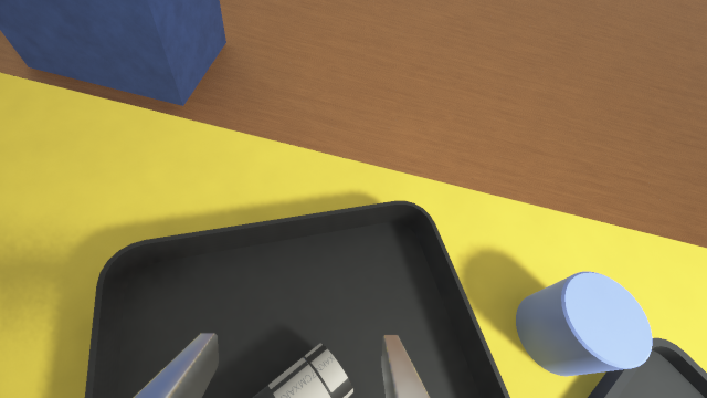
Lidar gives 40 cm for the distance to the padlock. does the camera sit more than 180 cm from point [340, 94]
no

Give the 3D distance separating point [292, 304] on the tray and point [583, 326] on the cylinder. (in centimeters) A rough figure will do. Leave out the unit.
18

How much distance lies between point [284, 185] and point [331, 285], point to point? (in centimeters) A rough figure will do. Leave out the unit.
10

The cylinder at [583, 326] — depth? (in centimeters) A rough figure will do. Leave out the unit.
20

